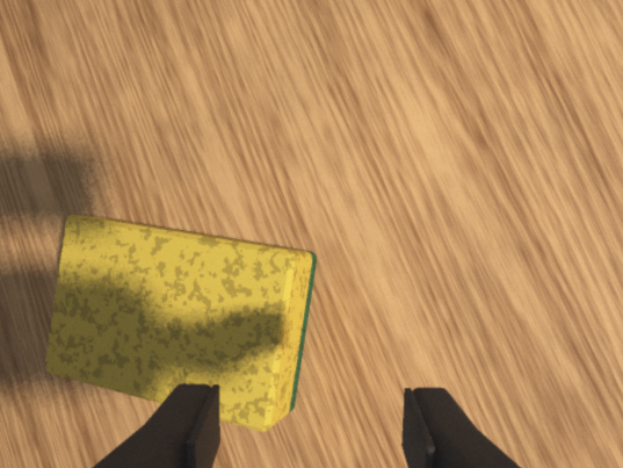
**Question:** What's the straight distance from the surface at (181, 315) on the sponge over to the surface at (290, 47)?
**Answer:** 132 millimetres.

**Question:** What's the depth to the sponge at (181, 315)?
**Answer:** 228 millimetres.

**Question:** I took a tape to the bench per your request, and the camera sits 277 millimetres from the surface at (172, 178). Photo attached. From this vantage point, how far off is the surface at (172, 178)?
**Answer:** 277 millimetres.

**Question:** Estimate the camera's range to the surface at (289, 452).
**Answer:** 252 millimetres.

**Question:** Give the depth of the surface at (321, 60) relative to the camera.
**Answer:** 255 millimetres.

